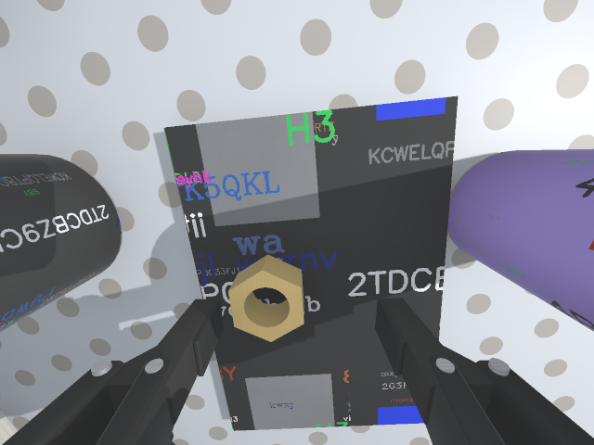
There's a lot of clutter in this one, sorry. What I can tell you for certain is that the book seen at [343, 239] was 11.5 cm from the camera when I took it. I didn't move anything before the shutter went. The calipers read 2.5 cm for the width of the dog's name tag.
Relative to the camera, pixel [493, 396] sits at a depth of 6.5 cm.
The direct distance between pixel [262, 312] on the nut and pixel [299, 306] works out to 2.3 cm.
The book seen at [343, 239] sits 11.5 cm from the camera.
